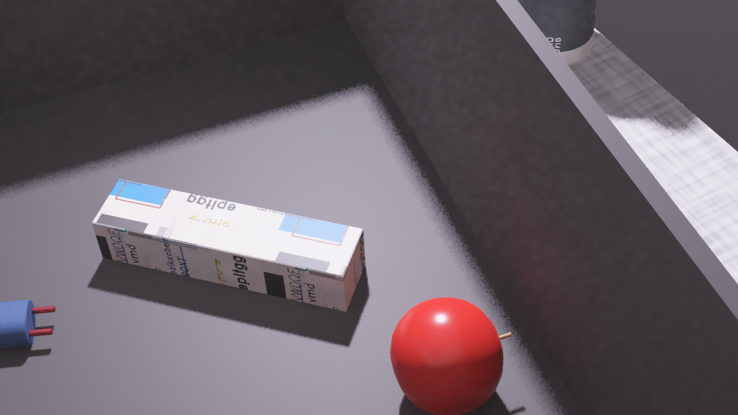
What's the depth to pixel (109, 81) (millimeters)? 965 mm
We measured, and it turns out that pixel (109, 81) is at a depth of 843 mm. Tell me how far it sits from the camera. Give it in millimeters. 843 mm
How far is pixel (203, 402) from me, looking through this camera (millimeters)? 656 mm
